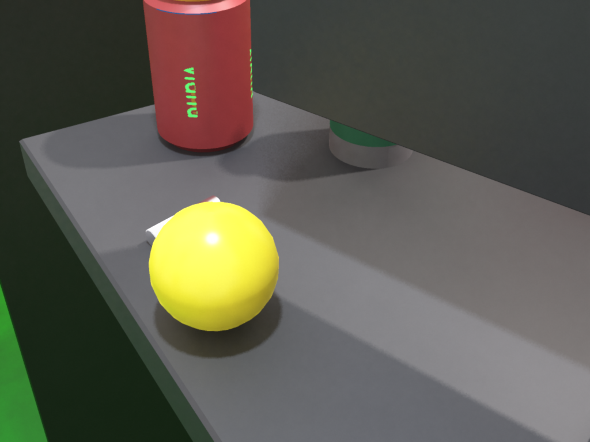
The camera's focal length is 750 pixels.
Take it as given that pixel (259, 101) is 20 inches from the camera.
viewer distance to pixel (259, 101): 20 inches.
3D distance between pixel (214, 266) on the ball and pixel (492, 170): 5 inches.
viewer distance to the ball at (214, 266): 12 inches.
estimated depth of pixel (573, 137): 10 inches.
